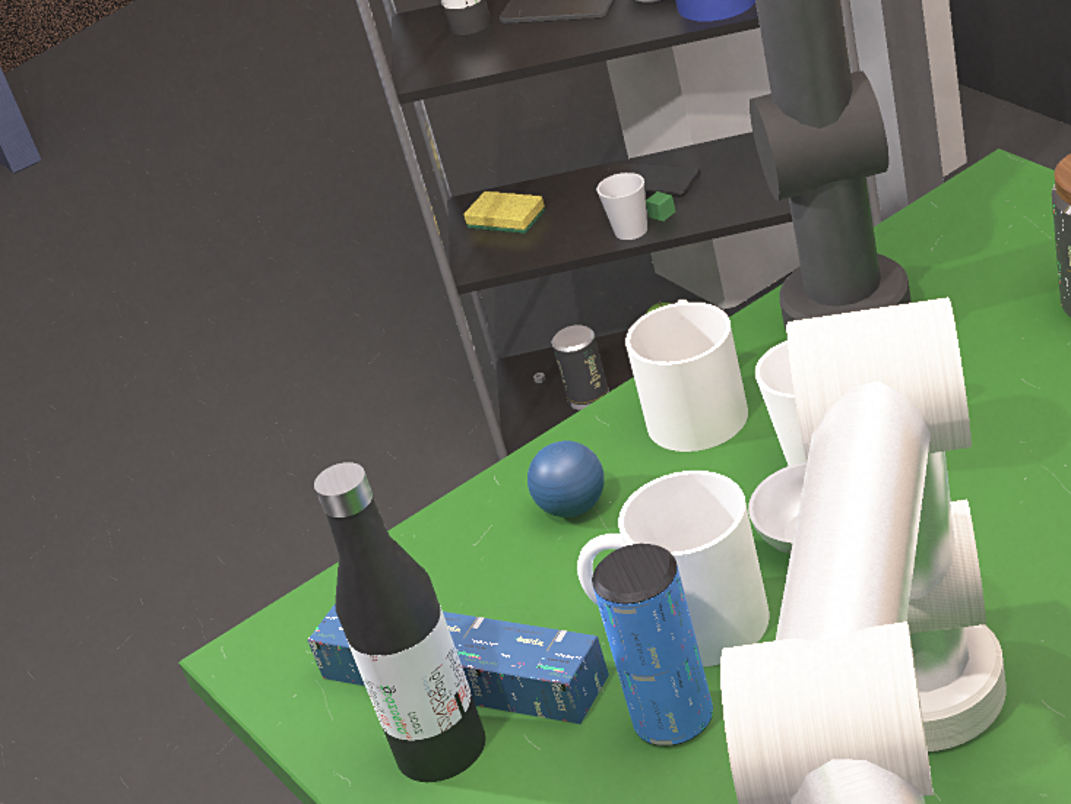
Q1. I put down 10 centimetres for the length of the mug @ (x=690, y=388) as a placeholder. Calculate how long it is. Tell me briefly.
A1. 11.7 centimetres end to end.

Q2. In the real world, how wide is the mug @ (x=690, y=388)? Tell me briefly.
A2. Something like 7.8 centimetres.

